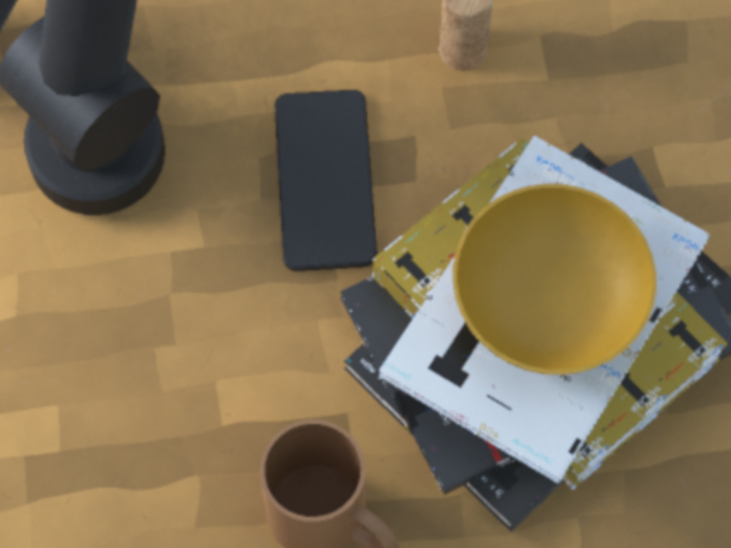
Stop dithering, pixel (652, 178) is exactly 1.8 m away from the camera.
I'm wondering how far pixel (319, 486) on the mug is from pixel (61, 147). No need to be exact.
0.4 m.
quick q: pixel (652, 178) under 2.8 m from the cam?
Yes.
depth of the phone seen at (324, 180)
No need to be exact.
1.8 m.
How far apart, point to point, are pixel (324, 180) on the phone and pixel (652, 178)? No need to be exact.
0.3 m.
